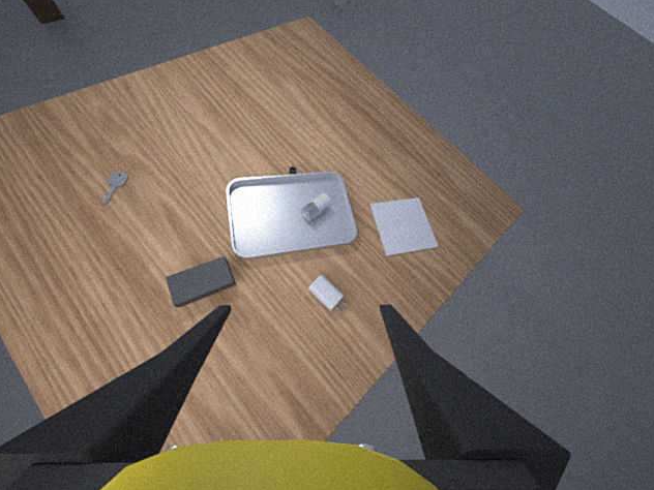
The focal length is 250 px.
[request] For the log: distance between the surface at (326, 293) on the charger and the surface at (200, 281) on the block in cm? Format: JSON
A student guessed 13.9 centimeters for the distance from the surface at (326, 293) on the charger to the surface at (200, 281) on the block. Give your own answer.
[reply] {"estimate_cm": 18}
